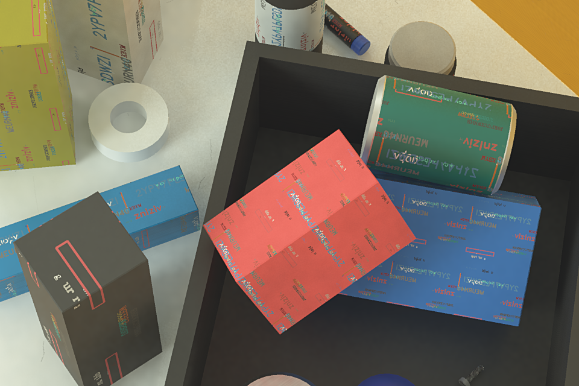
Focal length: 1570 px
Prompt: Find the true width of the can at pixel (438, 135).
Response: For the can at pixel (438, 135), the width is 7.3 cm.

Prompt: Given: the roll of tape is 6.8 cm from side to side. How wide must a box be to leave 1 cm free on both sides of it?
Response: That comes to 8.8 cm.

